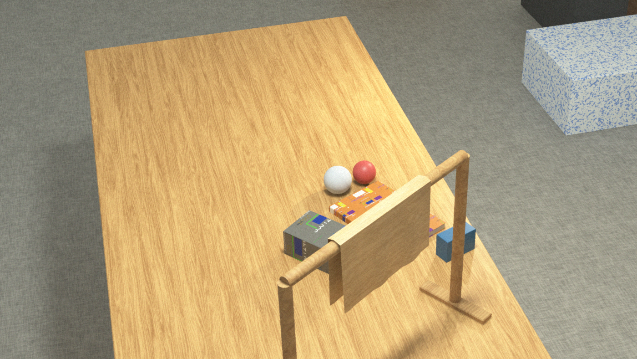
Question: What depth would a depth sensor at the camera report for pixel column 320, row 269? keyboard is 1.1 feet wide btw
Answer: The distance between the lens and pixel column 320, row 269 is 7.1 feet.

